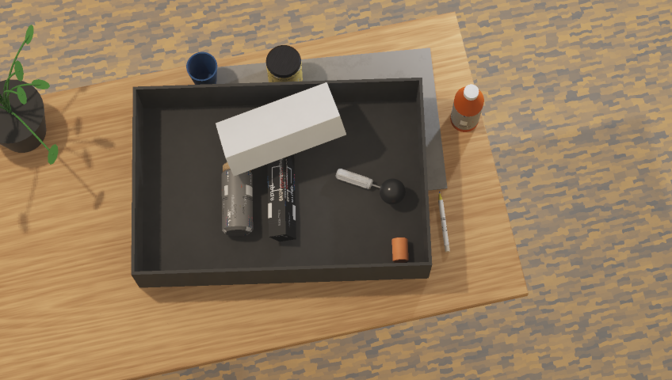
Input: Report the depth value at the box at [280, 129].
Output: 9.3 feet.
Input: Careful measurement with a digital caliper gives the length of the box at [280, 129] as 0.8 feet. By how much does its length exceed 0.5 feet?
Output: 0.3 feet.
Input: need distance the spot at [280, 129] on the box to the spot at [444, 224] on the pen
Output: 1.3 feet.
